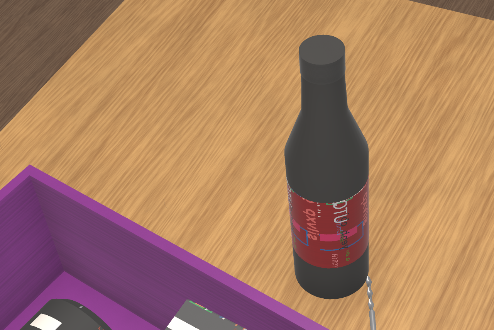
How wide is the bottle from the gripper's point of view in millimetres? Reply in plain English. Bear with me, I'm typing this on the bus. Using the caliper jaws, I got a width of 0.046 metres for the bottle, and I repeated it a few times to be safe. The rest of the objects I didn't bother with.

Measured across, the bottle comes to 46 millimetres.

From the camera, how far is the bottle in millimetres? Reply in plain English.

The camera depth at the bottle is 542 millimetres.

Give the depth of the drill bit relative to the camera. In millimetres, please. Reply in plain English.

Relative to the camera, the drill bit sits at a depth of 613 millimetres.

